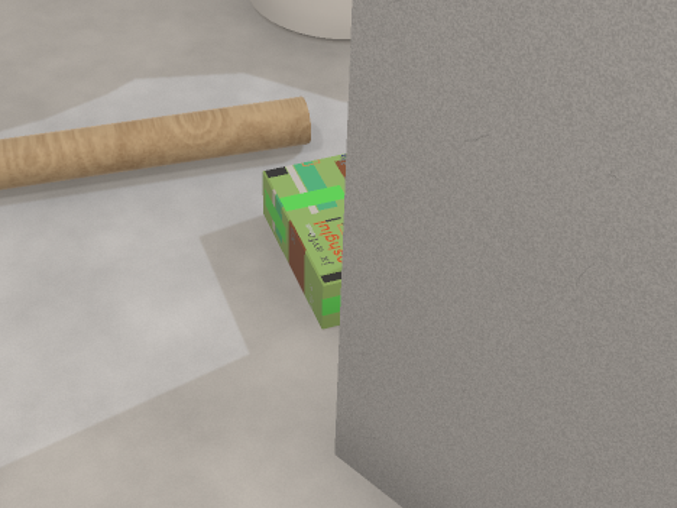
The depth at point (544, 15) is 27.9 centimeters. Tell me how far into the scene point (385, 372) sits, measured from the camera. 39.7 centimeters
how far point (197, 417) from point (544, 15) 23.3 centimeters
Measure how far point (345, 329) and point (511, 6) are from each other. 14.7 centimeters
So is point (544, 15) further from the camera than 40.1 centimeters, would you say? no
